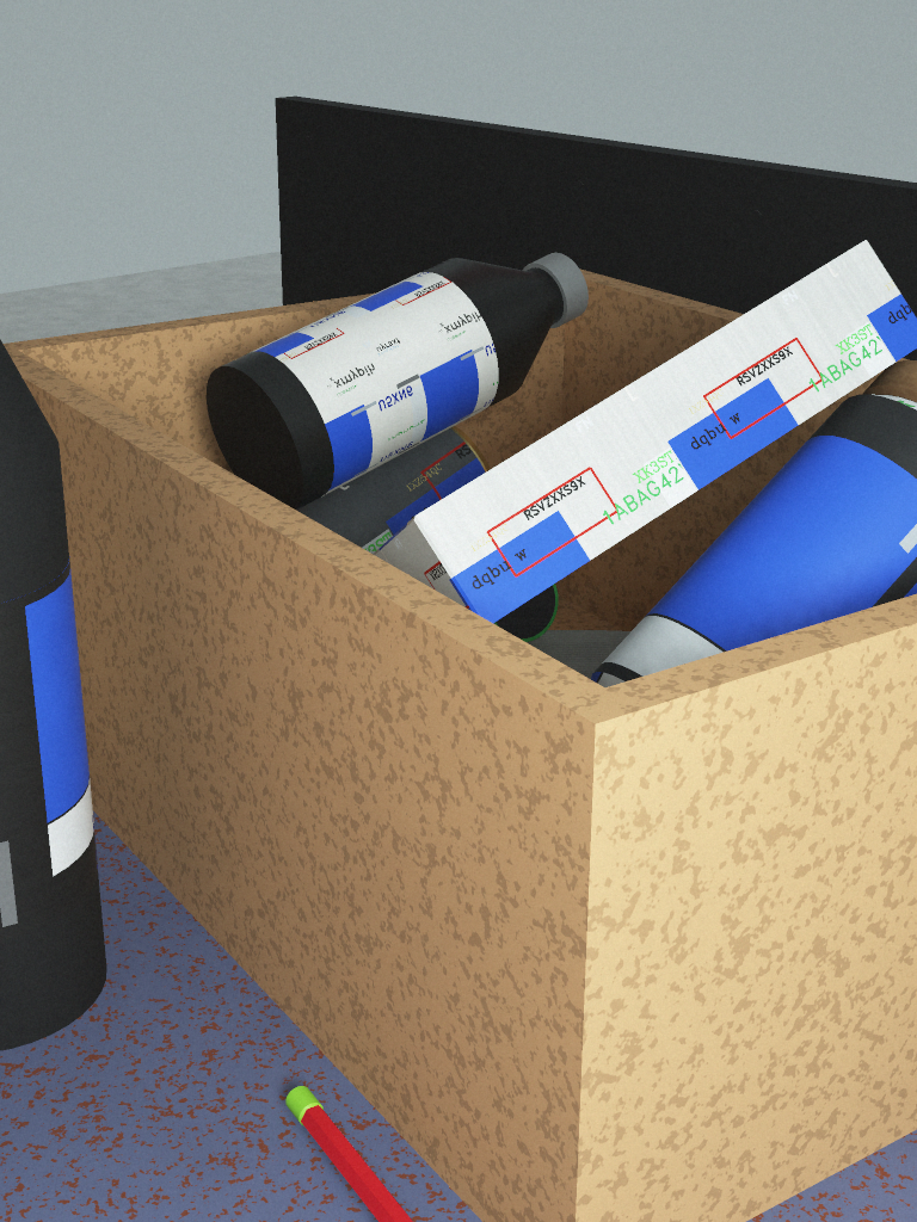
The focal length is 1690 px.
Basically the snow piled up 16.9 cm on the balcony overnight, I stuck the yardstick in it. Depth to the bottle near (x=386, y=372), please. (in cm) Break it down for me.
Real span ≈ 6.2 cm
Endpoints: (369, 297), (438, 435)
Span in pixels = √((438 − 369)² + (435 − 297)²) = 154 px
Distance = focal length × real span ÷ span in pixels = 1690 × 6.2 ÷ 154 = 68.0 cm
